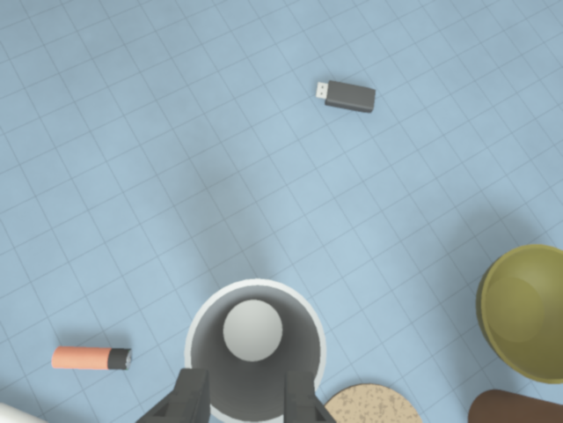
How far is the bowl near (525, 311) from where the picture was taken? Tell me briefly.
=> About 12 inches from the camera.
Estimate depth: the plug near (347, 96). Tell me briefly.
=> It's roughly 12.7 inches from the lens.
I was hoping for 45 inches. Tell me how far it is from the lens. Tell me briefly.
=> It's roughly 12.7 inches from the lens.
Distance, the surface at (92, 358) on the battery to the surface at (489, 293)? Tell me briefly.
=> About 12 inches apart.
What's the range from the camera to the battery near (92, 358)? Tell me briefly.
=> Somewhere near 10.2 inches.
